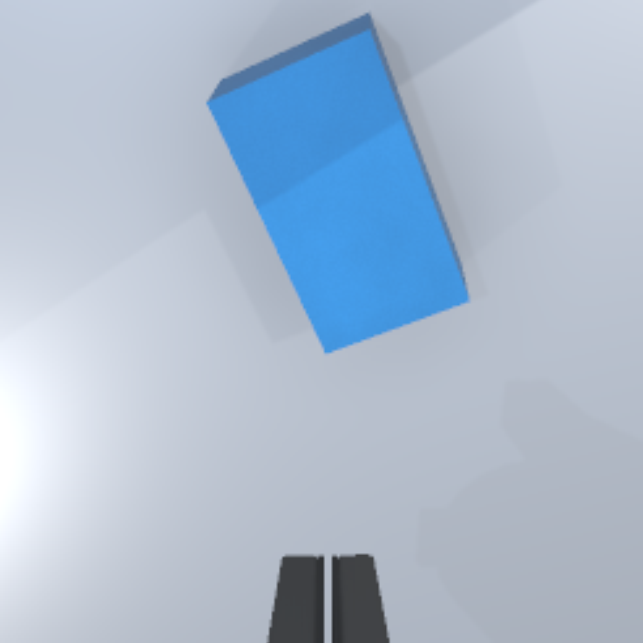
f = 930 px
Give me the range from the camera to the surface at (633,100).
~258 millimetres
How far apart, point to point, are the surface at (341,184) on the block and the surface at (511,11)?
~62 millimetres
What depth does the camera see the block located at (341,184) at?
~243 millimetres
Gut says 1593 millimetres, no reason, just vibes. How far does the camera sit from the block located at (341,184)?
~243 millimetres
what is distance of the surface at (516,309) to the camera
~284 millimetres
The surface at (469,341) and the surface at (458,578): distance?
~96 millimetres
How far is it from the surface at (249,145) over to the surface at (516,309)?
~97 millimetres
